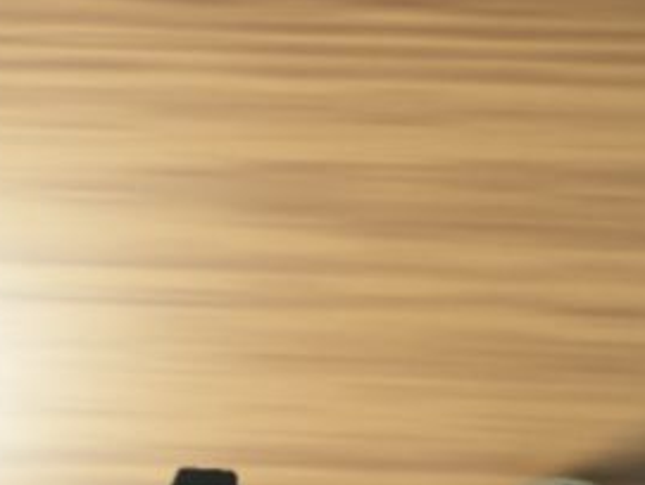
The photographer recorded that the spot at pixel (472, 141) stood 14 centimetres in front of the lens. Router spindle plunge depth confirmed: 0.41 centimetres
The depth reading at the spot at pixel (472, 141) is 14 centimetres.
